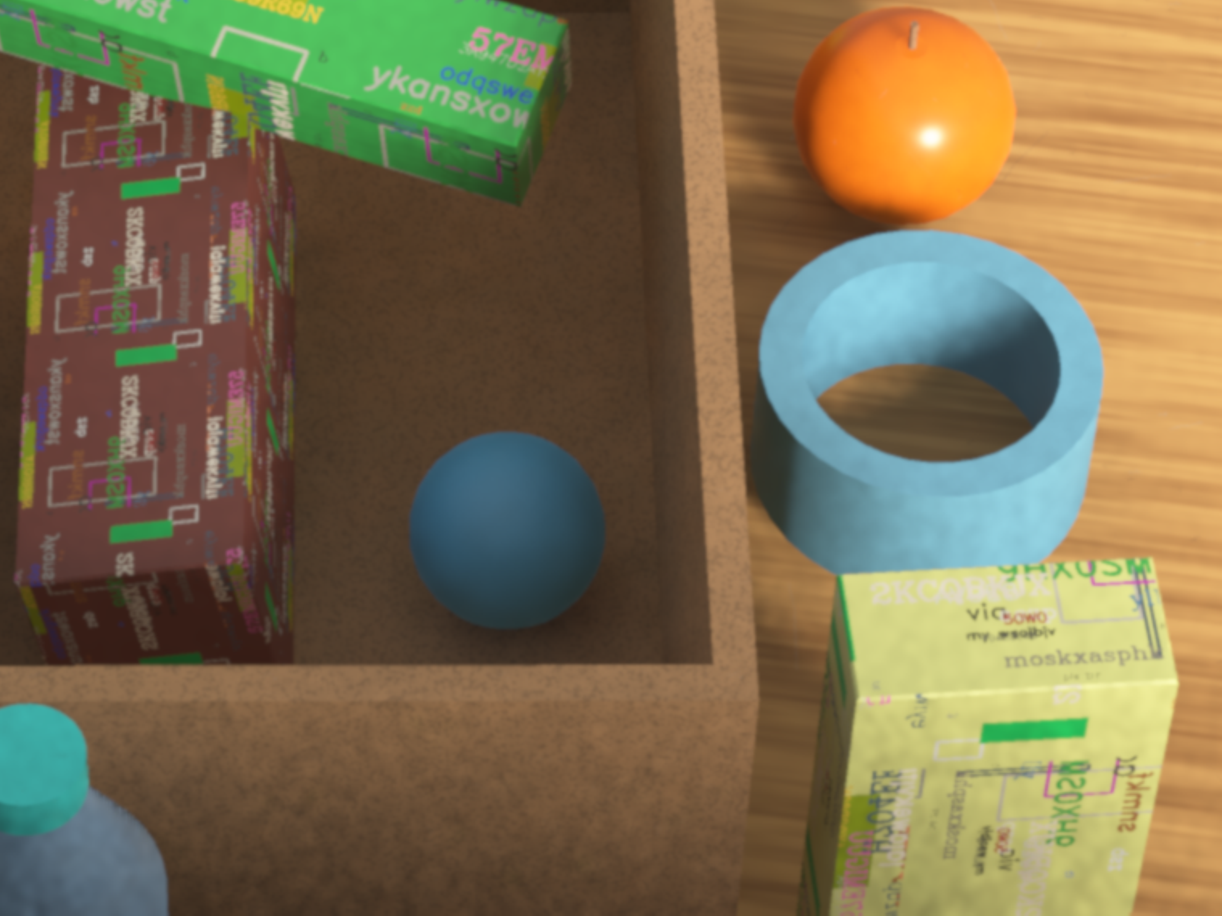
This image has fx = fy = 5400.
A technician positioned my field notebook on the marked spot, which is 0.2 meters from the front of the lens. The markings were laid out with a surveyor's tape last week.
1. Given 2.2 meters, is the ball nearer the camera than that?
yes
